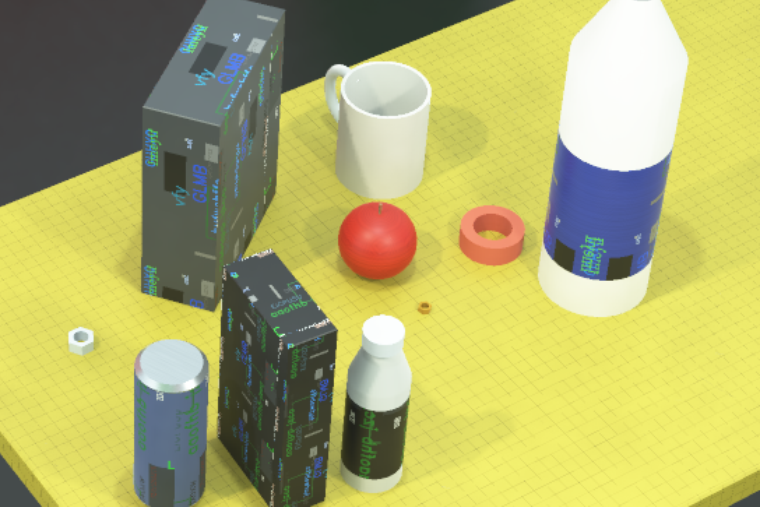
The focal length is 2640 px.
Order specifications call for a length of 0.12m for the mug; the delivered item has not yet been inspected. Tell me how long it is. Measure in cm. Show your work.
Distance ≈ 220.3 cm
Edges: (377, 62), (377, 199)
Span in pixels = 199 - 62 = 137 px
Real span = distance * span in pixels / focal length = 220.3 * 137 / 2640 = 11.4 cm
